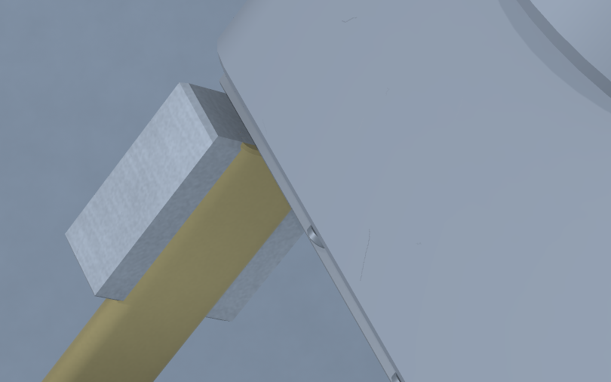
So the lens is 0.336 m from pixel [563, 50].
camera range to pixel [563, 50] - 0.336 m.
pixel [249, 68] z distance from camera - 0.4 m.
